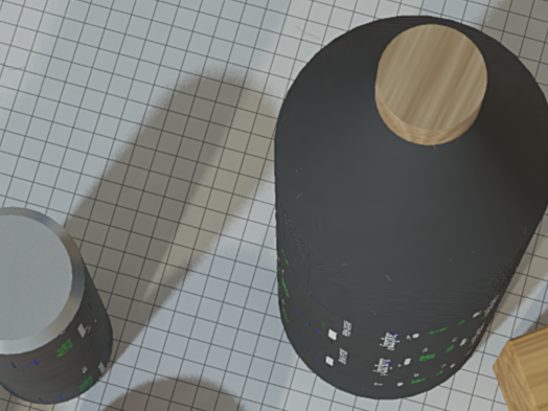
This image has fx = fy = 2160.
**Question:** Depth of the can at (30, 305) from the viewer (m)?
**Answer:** approx. 0.758 m

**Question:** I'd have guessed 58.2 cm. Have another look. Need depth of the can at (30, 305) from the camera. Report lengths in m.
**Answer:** approx. 0.758 m

